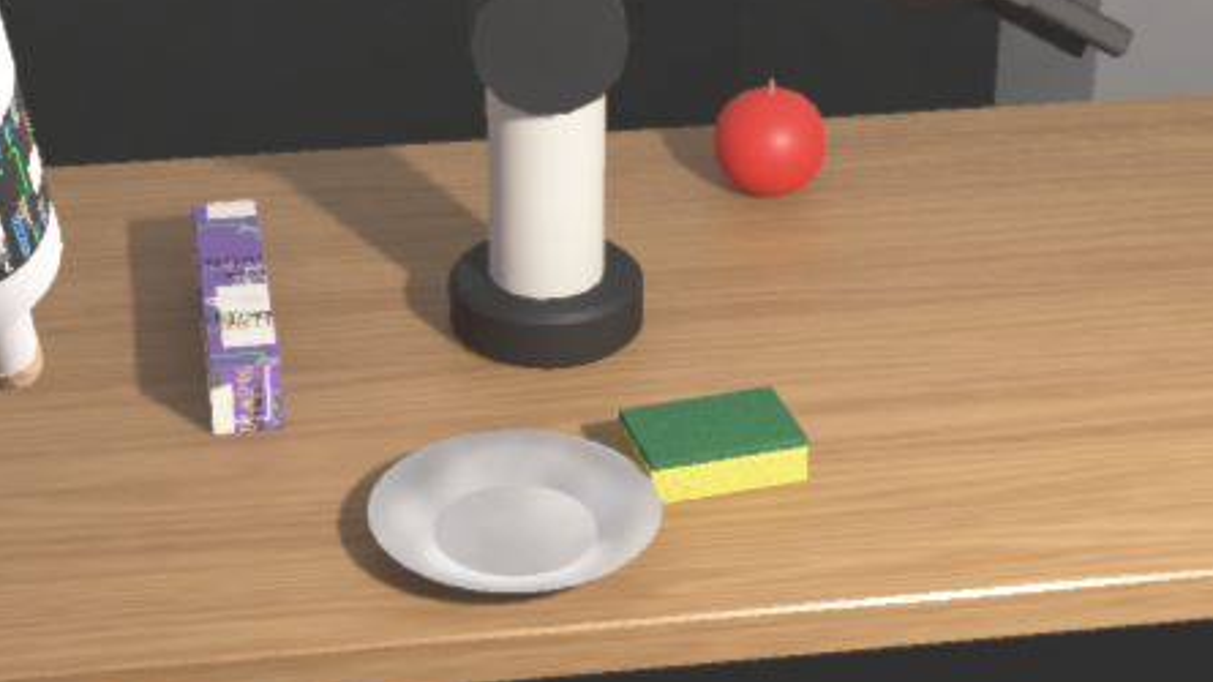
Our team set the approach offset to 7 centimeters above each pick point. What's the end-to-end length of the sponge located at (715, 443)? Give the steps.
Depth ≈ 147.4 cm
Edges: (632, 458), (799, 430)
Apparent size = √((799 − 632)² + (458 − 430)²) = 169 px
Focal length ≈ 2810 px
True size = depth × apparent size ÷ focal length = 147.4 × 169 ÷ 2810 = 8.9 cm
